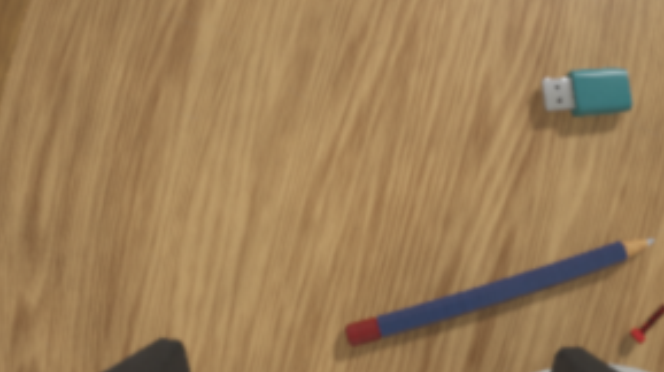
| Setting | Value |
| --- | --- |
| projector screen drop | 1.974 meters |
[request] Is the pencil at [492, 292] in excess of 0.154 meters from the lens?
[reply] Yes.
